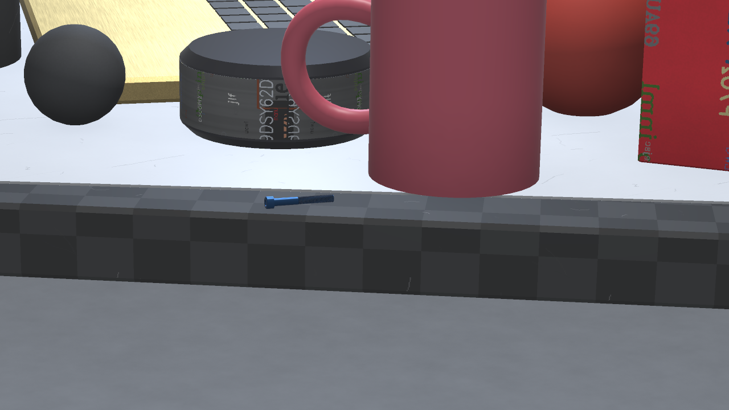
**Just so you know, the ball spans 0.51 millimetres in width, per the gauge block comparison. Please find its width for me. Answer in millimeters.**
It looks closer to 42 millimetres, so I'd double-check that 0.51 millimetres.

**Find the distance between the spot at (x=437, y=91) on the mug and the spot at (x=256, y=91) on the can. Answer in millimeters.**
96 millimetres

